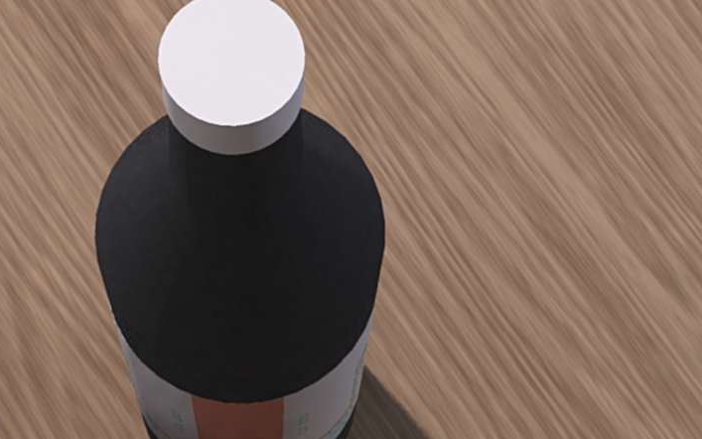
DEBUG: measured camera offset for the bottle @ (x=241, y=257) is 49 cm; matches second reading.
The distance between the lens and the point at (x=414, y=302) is 74 cm.
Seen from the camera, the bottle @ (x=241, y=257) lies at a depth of 49 cm.
